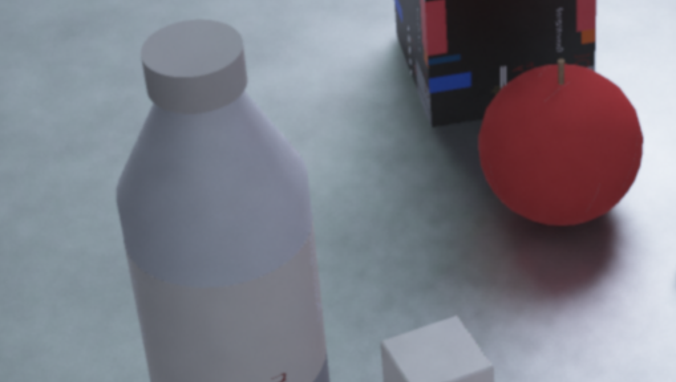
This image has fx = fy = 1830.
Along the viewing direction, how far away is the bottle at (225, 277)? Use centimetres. 55.1 centimetres
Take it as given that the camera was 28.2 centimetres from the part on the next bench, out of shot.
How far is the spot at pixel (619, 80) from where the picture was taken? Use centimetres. 79.2 centimetres
